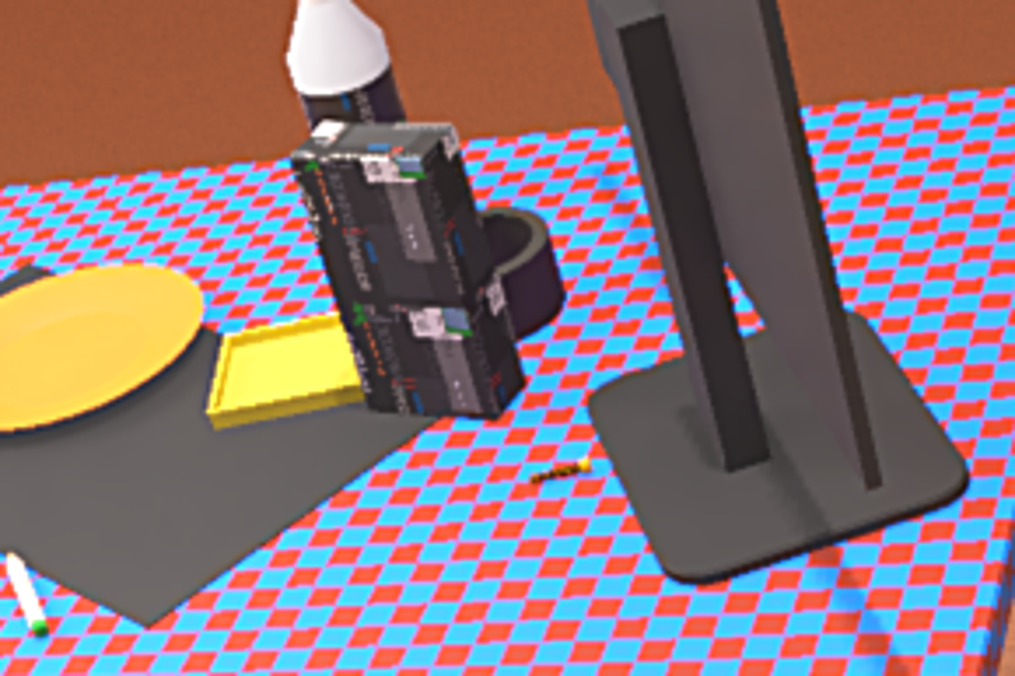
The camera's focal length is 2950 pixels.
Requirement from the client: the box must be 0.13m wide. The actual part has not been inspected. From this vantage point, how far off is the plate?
roughly 1.95m

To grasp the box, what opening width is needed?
roughly 0.1m

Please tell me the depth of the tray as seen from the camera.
roughly 1.84m

